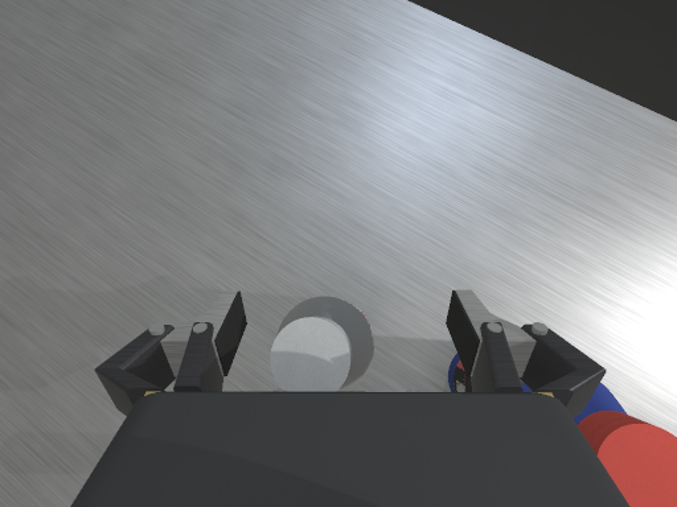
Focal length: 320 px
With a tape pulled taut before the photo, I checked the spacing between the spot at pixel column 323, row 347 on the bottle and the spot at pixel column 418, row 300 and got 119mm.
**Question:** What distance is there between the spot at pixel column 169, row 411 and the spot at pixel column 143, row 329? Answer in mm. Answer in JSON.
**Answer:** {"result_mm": 184}

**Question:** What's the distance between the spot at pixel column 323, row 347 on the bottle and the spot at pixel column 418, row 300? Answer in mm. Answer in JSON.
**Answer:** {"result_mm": 119}

